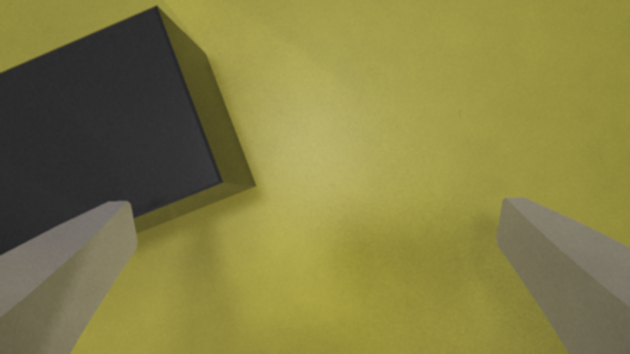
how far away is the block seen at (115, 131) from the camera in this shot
122 millimetres from the camera.
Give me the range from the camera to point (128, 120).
Somewhere near 122 millimetres.
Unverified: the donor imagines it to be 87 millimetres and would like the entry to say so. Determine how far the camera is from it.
Approximately 122 millimetres.
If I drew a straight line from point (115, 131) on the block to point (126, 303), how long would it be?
Roughly 75 millimetres in a straight line.
